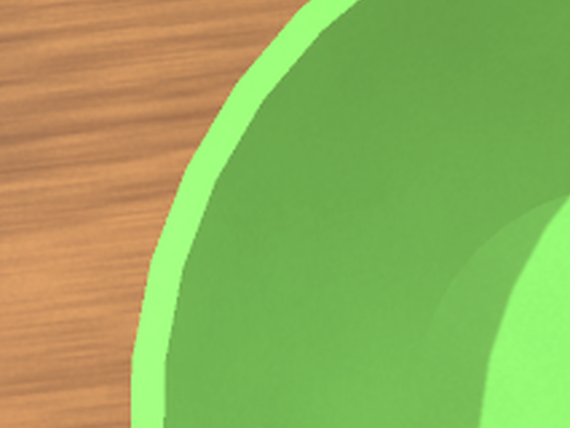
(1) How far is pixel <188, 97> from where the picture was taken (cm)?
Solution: ~12.4 cm.
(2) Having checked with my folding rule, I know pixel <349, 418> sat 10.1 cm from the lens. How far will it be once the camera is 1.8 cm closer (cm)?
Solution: 8.3 cm.
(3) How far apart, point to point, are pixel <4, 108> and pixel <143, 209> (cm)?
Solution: ~2.4 cm.
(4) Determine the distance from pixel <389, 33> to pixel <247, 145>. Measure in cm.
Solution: ~1.9 cm.
